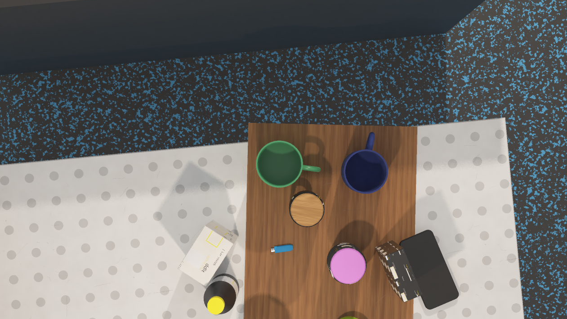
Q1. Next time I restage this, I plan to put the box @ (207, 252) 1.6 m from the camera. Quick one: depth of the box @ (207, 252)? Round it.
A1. Around 1.7 m.

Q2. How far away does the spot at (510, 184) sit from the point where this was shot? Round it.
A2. Around 1.8 m.

